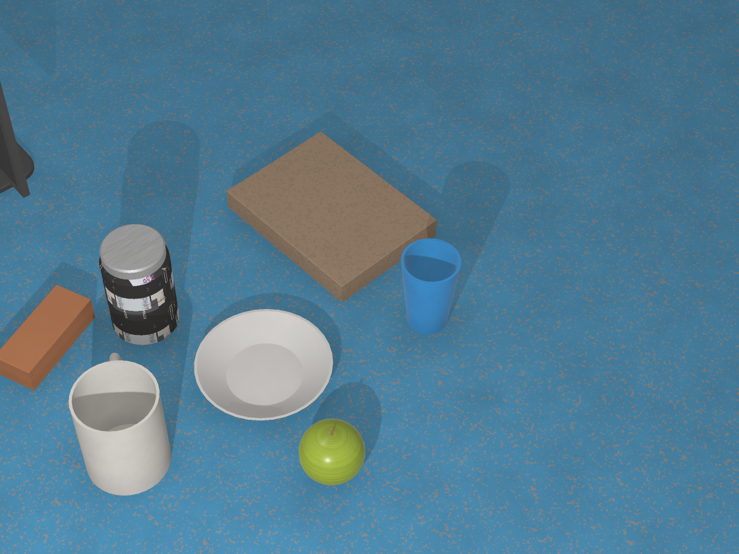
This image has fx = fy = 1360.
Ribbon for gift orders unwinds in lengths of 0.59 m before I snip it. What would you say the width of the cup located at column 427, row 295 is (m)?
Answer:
0.06 m
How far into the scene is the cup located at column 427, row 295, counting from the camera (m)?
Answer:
1.46 m
